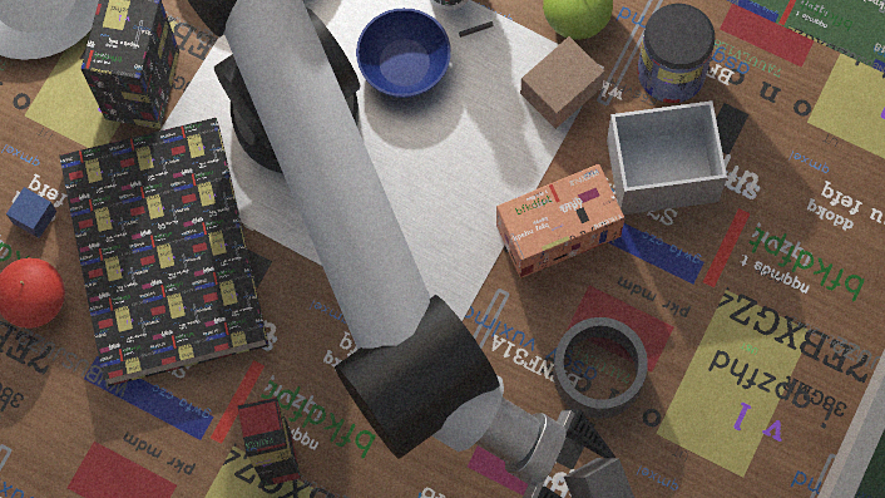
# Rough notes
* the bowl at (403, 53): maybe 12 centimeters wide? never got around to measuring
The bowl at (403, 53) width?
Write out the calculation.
Depth ≈ 232.9 cm
Opposite edges: (356, 52), (450, 52)
Size in pixels = 450 - 356 = 94 px
Focal length ≈ 2150 px
Physical size = depth × size in pixels / focal length = 232.9 × 94 / 2150 = 10.2 cm
